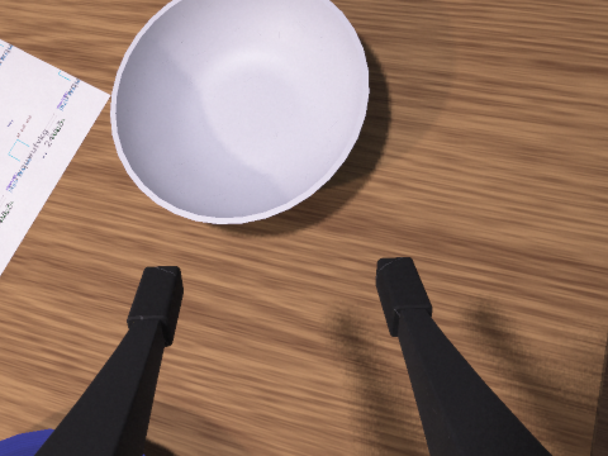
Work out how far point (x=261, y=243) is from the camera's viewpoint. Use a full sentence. Point (x=261, y=243) is at a depth of 0.279 m.
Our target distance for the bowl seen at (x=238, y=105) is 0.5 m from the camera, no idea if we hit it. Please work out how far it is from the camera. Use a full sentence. The bowl seen at (x=238, y=105) is at a depth of 0.293 m.
